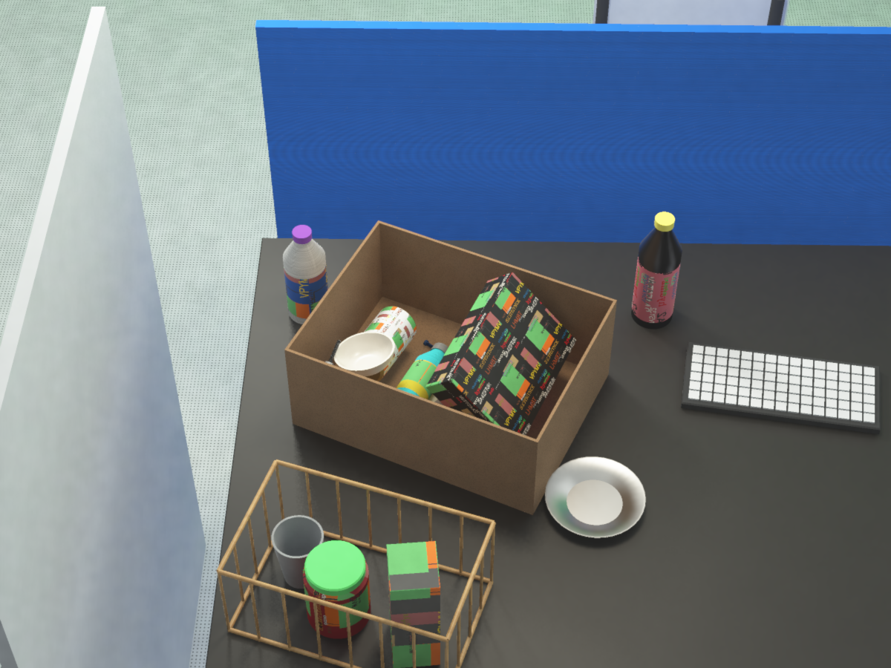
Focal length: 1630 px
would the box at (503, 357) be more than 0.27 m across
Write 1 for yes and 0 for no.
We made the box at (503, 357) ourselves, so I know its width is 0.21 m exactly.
0.
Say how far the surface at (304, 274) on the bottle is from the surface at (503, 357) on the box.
It comes to 0.47 m.
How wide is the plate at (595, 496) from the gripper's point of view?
0.19 m
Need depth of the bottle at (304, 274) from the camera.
Depth: 3.25 m.
